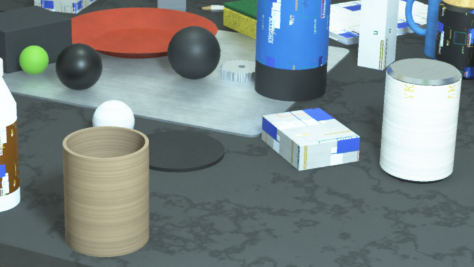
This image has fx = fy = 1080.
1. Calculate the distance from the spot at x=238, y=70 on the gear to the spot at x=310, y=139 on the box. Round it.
Approximately 26 centimeters.
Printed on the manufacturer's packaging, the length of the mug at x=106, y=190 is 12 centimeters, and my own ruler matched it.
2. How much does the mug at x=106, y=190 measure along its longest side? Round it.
12 centimeters.
